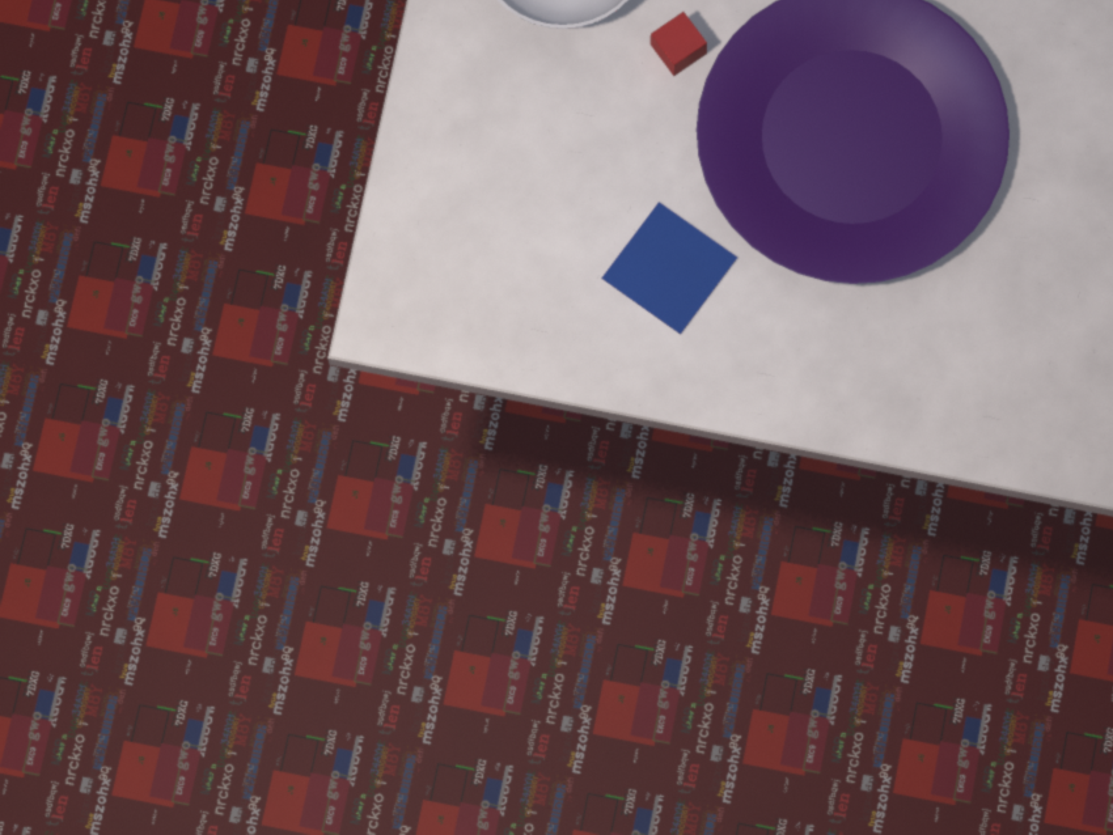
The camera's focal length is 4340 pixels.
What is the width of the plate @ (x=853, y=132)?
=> 0.27 metres.
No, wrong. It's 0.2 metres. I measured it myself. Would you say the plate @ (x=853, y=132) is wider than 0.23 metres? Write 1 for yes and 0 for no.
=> 0
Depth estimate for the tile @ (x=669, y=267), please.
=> 2.77 metres.
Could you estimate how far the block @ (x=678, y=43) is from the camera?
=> 2.79 metres.
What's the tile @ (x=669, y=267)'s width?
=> 0.06 metres.
